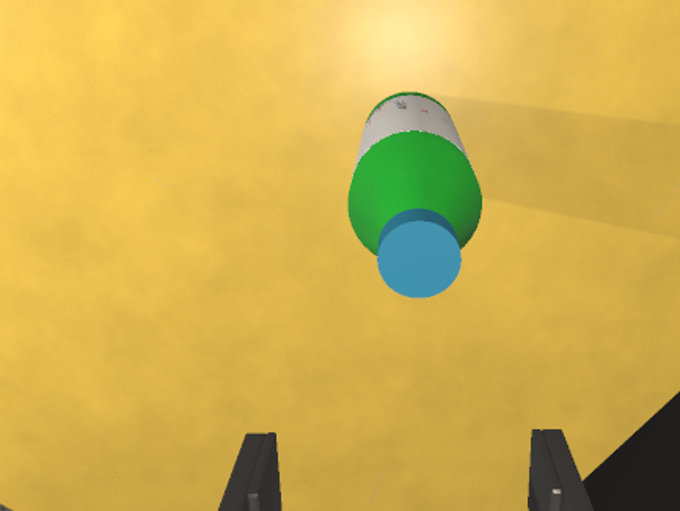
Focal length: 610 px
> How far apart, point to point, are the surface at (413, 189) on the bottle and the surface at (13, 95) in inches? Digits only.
11.7
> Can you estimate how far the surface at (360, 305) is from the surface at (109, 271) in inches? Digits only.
7
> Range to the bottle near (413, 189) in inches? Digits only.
9.3
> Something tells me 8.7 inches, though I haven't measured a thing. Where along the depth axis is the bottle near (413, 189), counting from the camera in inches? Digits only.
9.3
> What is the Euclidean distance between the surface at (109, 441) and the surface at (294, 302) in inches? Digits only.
7.5
